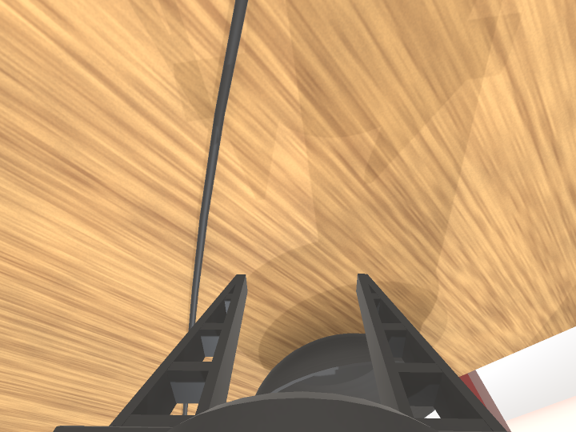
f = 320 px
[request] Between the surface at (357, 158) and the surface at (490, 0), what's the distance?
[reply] Roughly 0.063 meters.
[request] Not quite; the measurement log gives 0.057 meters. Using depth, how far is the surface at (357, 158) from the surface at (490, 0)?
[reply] 0.057 meters, going by the figure you gave.
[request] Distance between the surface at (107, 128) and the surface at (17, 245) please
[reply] Straight line: 0.065 meters.
